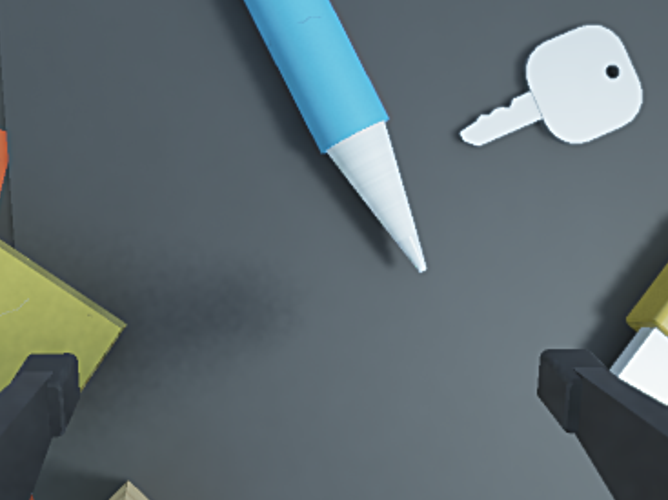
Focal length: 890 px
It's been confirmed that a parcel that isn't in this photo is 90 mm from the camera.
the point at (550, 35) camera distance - 242 mm
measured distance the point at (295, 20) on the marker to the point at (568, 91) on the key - 76 mm
